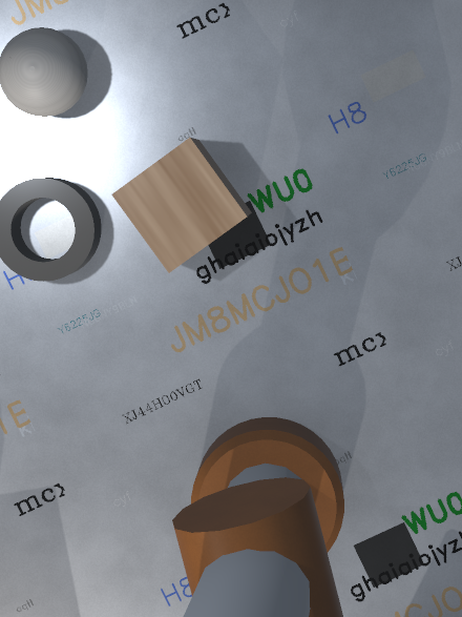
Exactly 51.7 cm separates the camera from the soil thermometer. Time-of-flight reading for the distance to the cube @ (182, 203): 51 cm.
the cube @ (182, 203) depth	51 cm
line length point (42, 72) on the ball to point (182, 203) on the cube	9 cm
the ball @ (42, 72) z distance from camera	51 cm
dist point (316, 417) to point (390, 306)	6.9 cm
